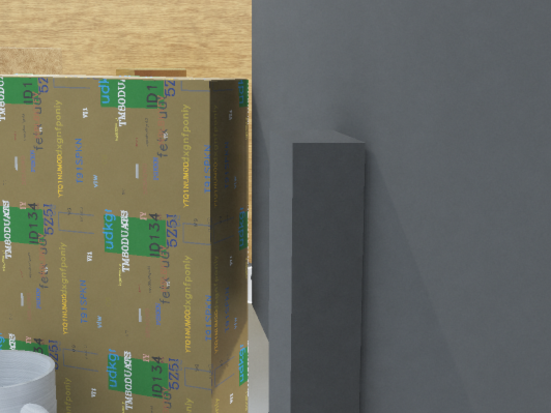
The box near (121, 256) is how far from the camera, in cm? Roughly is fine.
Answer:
63 centimetres
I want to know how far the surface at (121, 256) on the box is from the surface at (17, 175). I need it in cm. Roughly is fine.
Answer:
10 centimetres
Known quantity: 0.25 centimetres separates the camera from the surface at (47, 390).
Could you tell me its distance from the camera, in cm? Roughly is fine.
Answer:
I think there's been a mix-up: it looks like 61 centimetres, not 0.25 centimetres.
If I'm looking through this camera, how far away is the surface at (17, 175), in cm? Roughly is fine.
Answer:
66 centimetres
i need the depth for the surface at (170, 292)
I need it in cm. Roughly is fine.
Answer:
62 centimetres
